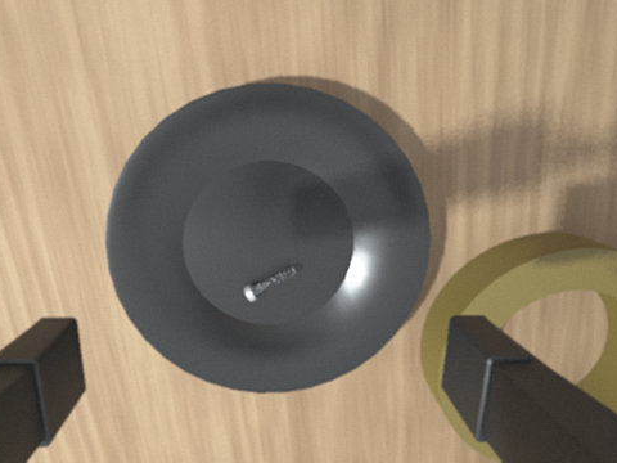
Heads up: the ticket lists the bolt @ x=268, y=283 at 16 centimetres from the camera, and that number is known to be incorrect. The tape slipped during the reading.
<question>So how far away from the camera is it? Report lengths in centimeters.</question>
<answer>19</answer>
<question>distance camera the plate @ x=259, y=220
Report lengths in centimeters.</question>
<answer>18.7</answer>
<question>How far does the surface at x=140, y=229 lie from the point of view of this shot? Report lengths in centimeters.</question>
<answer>17.5</answer>
